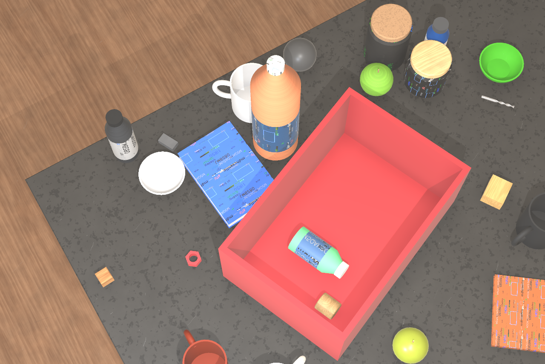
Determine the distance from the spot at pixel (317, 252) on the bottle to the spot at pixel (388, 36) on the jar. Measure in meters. Approx. 0.43 meters.
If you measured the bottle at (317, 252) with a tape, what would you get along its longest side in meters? Approx. 0.11 meters.
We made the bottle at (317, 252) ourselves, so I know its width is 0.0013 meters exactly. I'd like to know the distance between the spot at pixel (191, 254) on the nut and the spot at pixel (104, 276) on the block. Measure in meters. Approx. 0.16 meters.
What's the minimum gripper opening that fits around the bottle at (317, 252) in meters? That 0.0013 meters doesn't fit this picture. I'd estimate 0.05 meters.
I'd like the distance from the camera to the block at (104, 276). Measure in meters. Approx. 1.72 meters.
